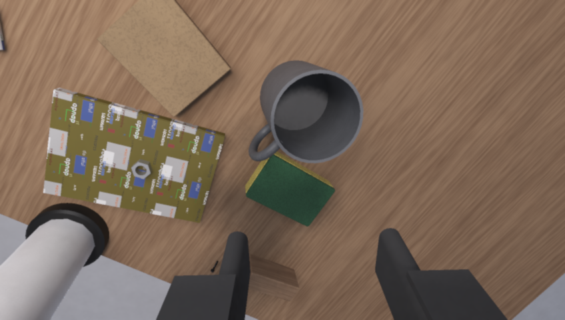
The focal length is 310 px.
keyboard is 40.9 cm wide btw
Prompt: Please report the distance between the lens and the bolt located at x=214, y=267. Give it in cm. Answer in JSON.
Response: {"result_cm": 46}

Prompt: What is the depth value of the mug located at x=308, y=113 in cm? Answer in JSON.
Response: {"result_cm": 39.3}

